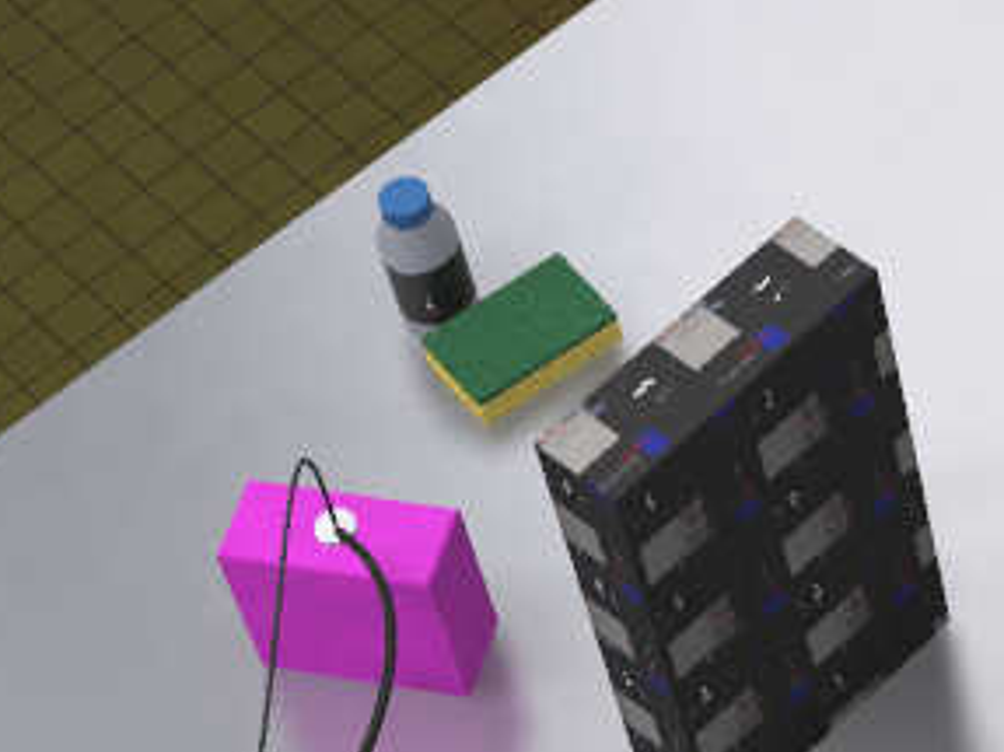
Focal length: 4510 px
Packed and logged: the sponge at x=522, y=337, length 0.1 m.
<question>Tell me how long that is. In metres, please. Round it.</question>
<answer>0.1 m</answer>
